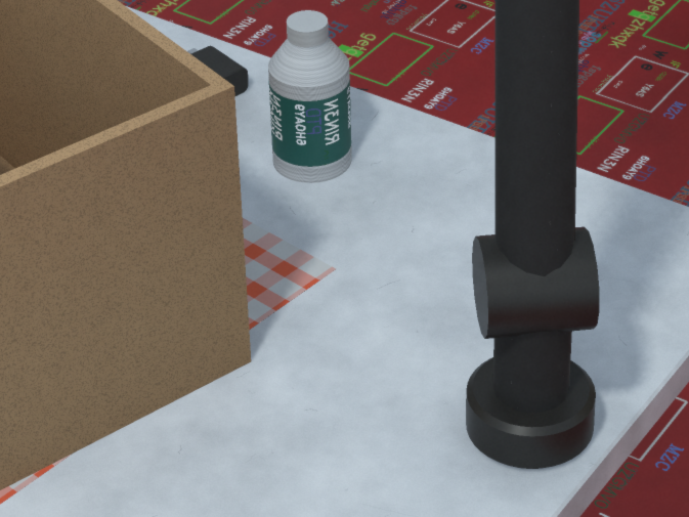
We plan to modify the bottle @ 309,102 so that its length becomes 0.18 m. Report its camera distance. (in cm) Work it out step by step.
Physical size: about 13.1 cm
Edges: (307, 10), (312, 182)
Size in pixels = sqrt((312 - 307)^2 + (182 - 10)^2) = 172 px
Focal length: about 2150 px
Depth = focal length * physical size / size in pixels = 2150 * 13.1 / 172 = 163.8 cm
